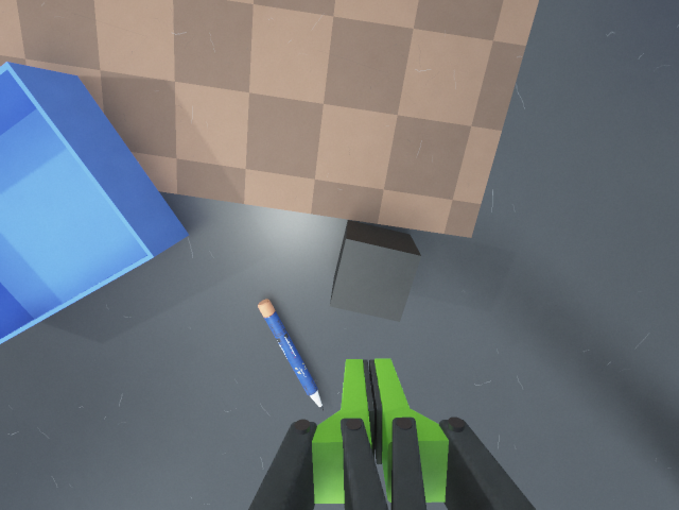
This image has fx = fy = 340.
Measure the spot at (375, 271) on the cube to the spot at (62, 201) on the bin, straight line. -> 249 millimeters
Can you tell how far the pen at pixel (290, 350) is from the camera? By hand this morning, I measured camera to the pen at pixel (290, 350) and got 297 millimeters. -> 297 millimeters
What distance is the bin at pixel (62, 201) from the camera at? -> 268 millimeters
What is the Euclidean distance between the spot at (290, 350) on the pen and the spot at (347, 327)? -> 53 millimeters
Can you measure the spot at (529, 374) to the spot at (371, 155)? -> 238 millimeters
